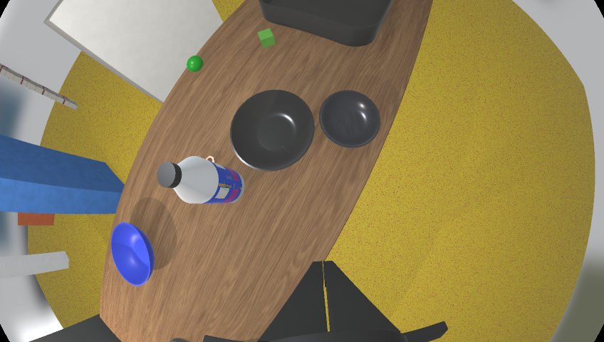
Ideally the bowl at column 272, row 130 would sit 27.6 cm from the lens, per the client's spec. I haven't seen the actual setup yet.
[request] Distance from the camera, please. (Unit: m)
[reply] 0.406m.
